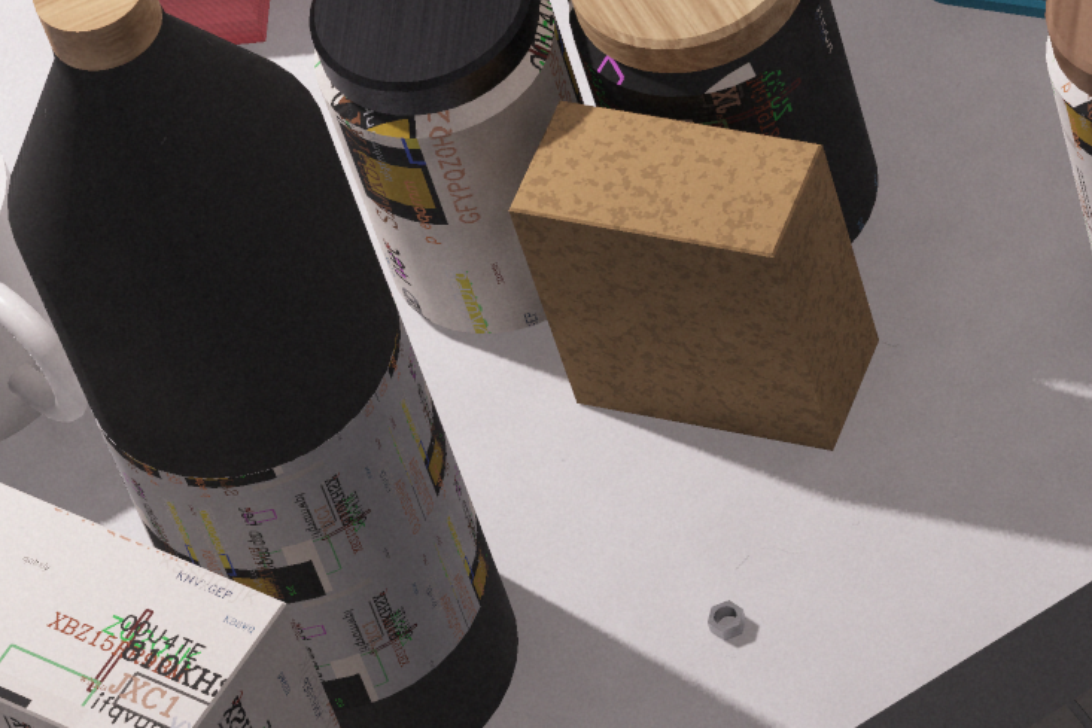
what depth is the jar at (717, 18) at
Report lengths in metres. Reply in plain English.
Seen from the camera, the jar at (717, 18) lies at a depth of 1.86 m.
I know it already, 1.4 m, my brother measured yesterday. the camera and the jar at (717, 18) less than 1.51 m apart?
yes
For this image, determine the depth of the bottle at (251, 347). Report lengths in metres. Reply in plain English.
The camera sees the bottle at (251, 347) at a depth of 1.28 m.
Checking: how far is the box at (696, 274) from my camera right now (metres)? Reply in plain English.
The camera sees the box at (696, 274) at a depth of 1.4 m.
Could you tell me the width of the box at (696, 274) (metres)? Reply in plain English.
The physical width of the box at (696, 274) comes out to 0.08 m.
